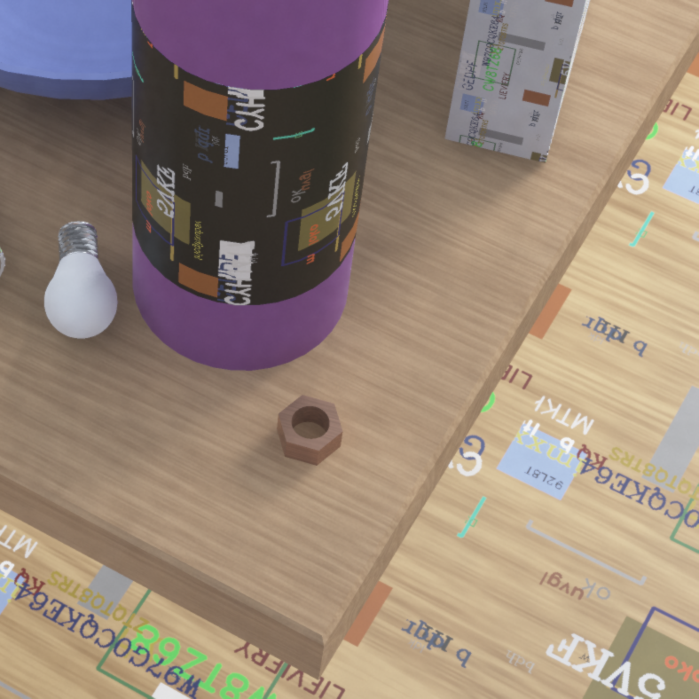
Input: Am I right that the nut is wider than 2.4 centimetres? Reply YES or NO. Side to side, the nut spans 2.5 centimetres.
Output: YES
